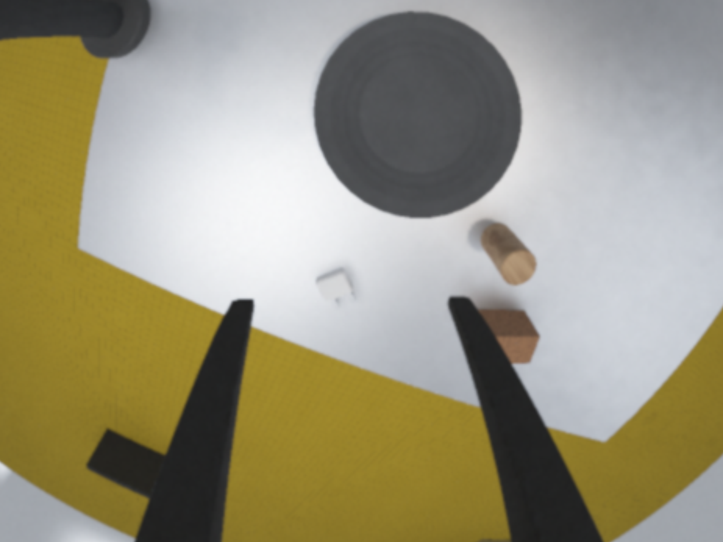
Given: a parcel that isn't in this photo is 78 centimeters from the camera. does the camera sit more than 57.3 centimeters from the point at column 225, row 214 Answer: No
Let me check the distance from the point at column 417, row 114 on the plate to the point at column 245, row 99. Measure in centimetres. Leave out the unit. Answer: 17.5
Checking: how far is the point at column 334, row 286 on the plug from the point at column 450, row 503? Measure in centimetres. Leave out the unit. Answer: 225.8
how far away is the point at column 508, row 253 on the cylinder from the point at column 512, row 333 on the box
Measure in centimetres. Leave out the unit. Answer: 12
